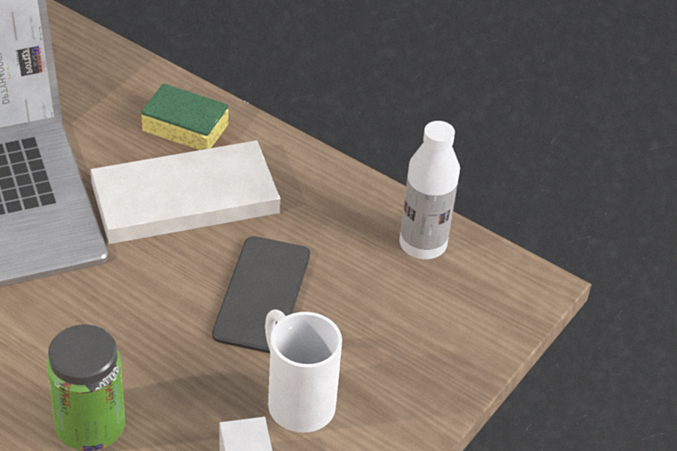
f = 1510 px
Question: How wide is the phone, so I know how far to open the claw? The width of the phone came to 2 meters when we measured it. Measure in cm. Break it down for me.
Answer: 2 meters can't be right, so I'll go by the picture.
Depth ≈ 158.1 cm
Opposite edges: (229, 282), (294, 306)
Apparent size = √((294 - 229)² + (306 - 282)²) = 69 px
True size = depth · apparent size / focal length = 158.1 · 69 / 1510 = 7.2 cm
